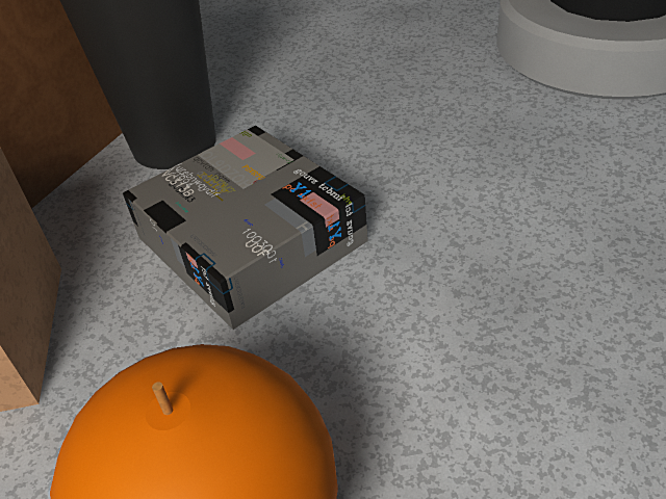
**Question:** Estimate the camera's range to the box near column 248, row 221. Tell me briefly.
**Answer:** Depth: 11.2 inches.

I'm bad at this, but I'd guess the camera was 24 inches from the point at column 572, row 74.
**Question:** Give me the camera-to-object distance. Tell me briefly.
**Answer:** Close to 14.9 inches.

